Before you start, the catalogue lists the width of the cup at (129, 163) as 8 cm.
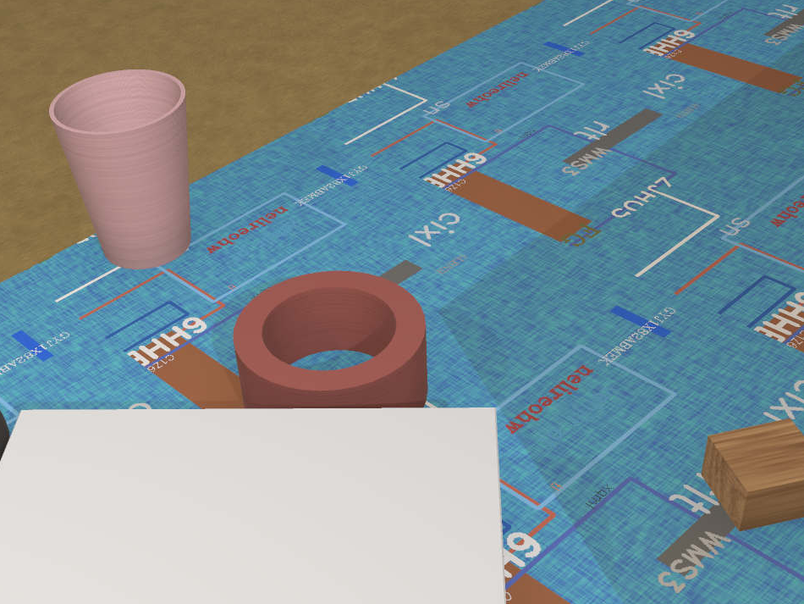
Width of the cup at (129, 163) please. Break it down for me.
Real size ≈ 8.0 cm, as given
No estimate is needed, so the answer is 8.0 cm.
